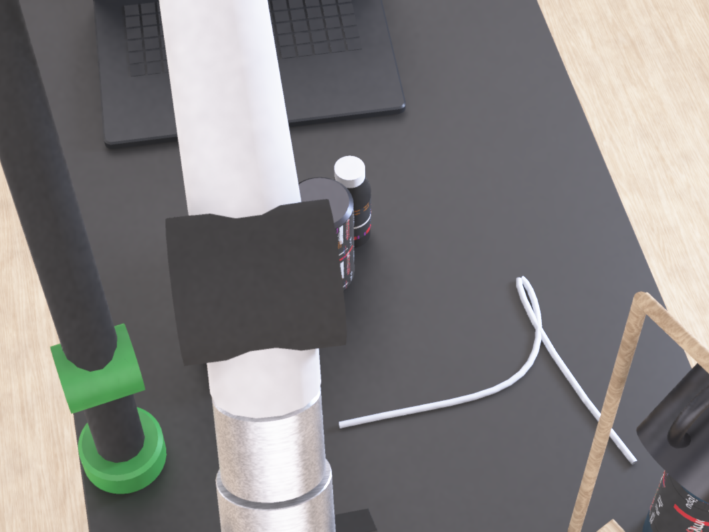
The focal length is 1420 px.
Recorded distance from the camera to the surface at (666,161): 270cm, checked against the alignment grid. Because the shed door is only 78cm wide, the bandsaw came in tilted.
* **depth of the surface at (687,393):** 89.4cm
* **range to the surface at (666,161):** 270cm
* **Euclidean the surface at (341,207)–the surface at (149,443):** 28.2cm
